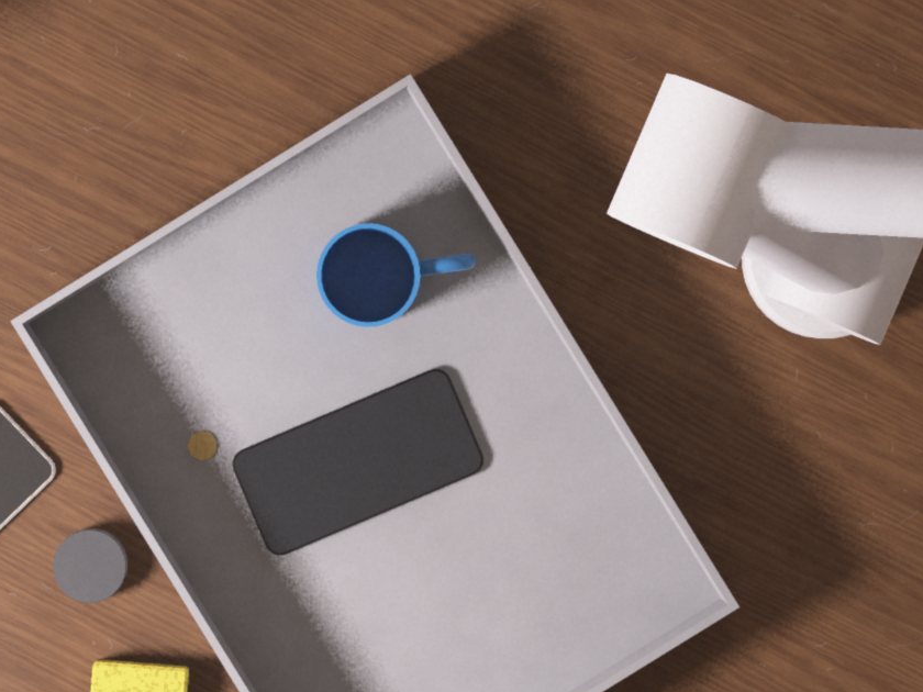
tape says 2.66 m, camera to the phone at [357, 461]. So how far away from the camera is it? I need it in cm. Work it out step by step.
Distance ≈ 266.0 cm, as given
There's nothing to calculate: the depth is 266.0 cm.
